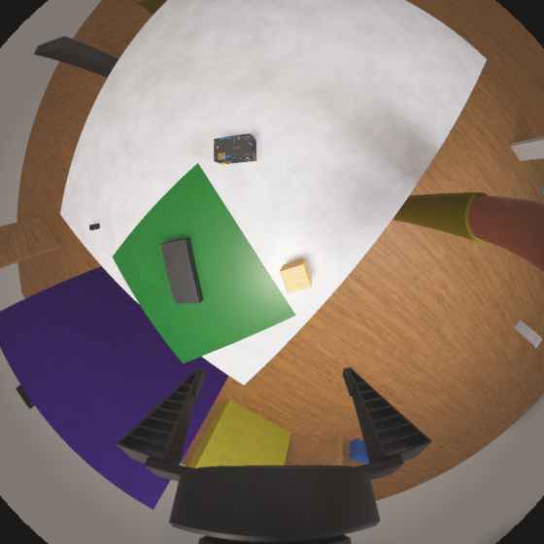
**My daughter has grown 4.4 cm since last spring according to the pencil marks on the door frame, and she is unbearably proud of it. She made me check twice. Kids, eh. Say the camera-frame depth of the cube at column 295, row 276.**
That's 32.8 cm.

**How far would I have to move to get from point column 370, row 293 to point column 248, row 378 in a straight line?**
It's about 97.1 cm.

